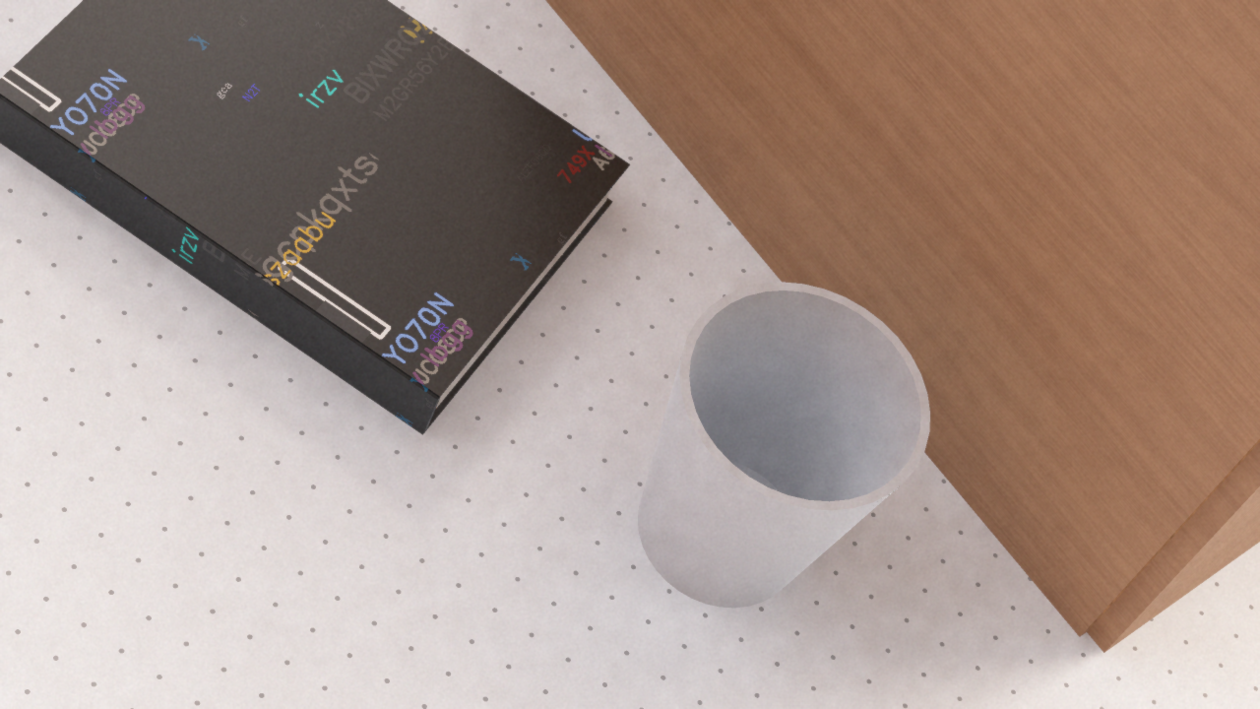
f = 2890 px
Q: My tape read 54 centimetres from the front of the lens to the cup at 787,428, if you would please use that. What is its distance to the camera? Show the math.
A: Depth: about 54.0 cm (your figure)
So the depth is 54.0 cm.
